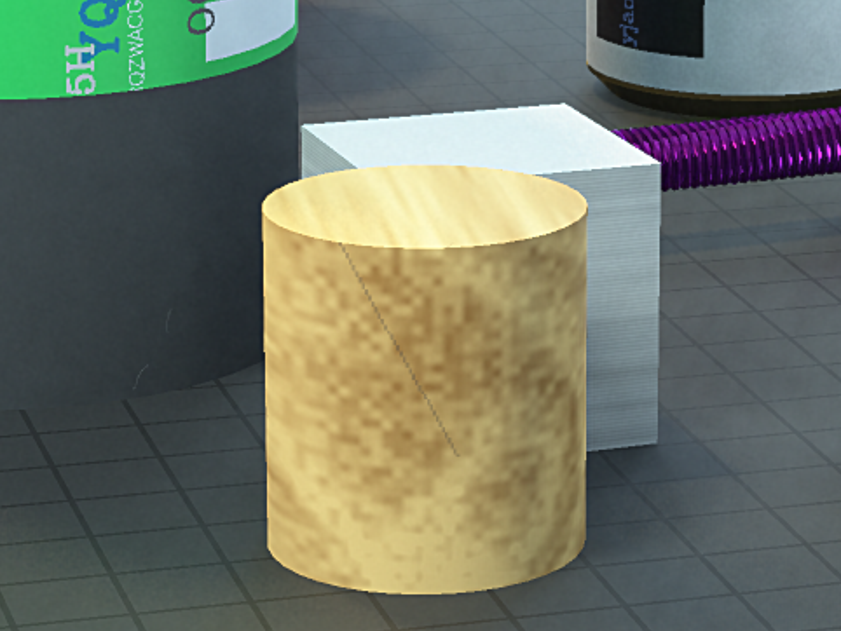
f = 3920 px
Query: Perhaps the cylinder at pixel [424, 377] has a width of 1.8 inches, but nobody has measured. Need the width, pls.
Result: 1.4 inches
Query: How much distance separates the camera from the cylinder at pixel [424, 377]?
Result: Somewhere near 16.7 inches.
